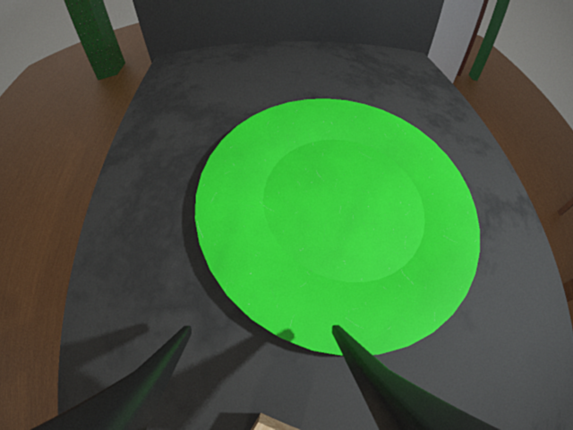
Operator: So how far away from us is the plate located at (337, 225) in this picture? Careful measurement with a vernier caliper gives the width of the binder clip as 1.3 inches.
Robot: About 8.2 inches.
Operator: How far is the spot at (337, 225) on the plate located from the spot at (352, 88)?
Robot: About 8.3 inches.
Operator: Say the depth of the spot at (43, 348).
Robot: About 32.6 inches.
